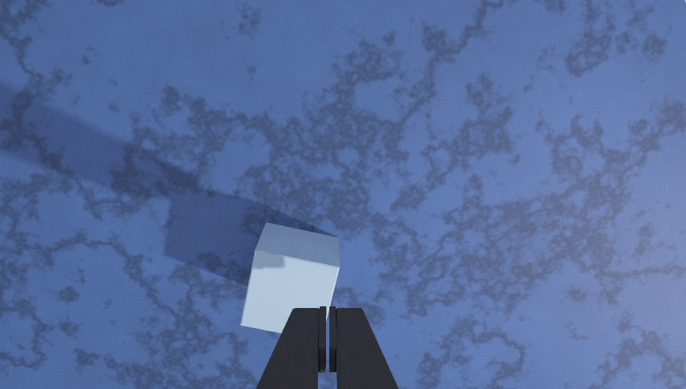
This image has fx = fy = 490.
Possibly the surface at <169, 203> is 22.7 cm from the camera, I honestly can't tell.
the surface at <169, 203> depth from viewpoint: 17.2 cm.
